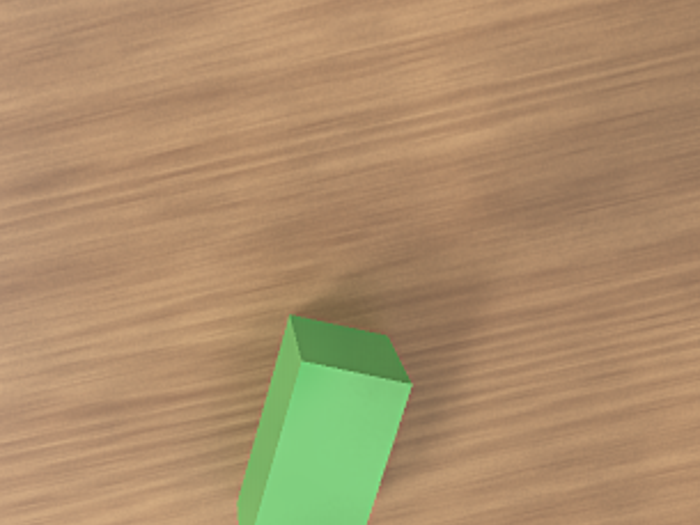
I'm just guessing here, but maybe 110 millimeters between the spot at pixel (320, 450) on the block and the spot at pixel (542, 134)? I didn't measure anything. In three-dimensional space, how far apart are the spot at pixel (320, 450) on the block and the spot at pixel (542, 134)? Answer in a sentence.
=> I get 87 millimeters.
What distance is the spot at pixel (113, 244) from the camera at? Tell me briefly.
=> Roughly 220 millimeters.
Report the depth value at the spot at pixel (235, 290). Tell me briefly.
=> Roughly 228 millimeters.
